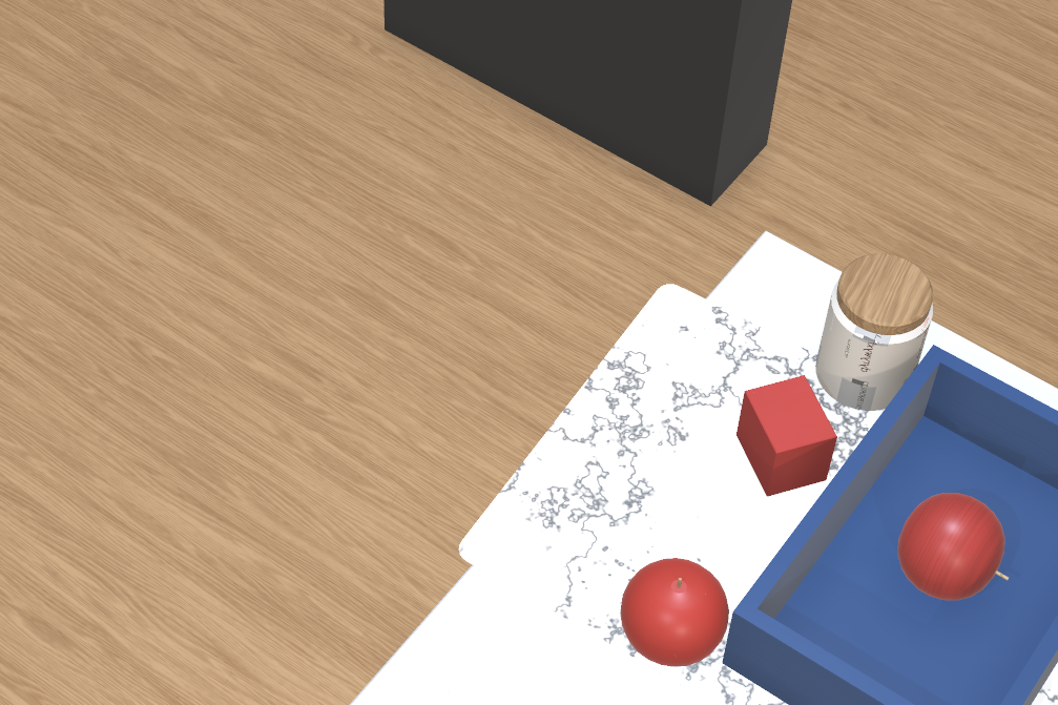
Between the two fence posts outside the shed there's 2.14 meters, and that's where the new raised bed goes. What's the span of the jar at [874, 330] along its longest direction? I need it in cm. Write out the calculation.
Distance from the camera ≈ 164.9 cm
Edges: (856, 408), (894, 256)
Size in the image = √((894 - 856)² + (408 - 256)²) = 157 px
Focal length ≈ 2070 px
Physical size = distance from the camera · size in the image / focal length = 164.9 · 157 / 2070 = 12.5 cm
